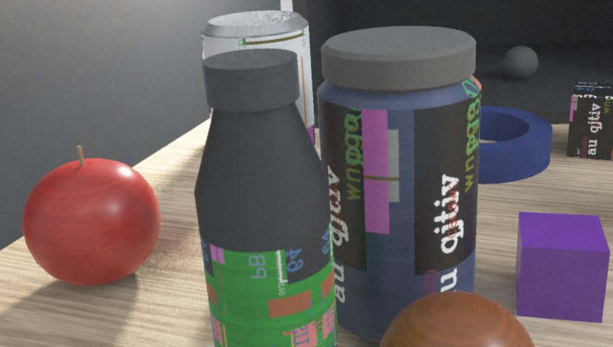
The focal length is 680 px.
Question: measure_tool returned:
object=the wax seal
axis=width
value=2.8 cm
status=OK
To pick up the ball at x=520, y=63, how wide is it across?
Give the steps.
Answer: Distance ≈ 64.3 cm
Edges: (508, 75), (533, 50)
Apparent span = √((533 − 508)² + (75 − 50)²) = 35 px
True span = distance × apparent span ÷ focal length = 64.3 × 35 ÷ 680 = 3.3 cm
